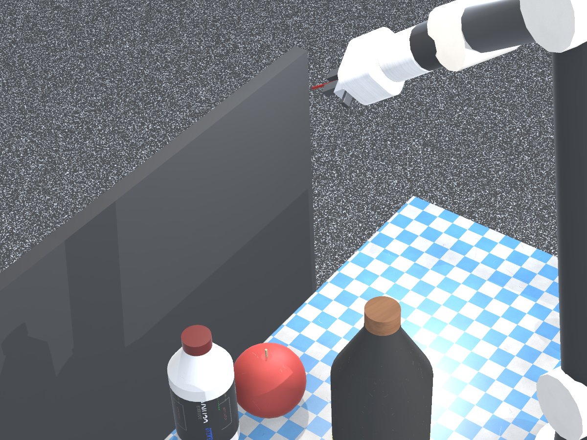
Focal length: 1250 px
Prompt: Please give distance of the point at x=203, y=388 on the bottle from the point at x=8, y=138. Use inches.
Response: 84 inches

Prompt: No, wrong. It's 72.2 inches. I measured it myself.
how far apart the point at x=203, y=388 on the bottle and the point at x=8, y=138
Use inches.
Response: 72.2 inches

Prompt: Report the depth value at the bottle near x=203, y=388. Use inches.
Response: 41.8 inches

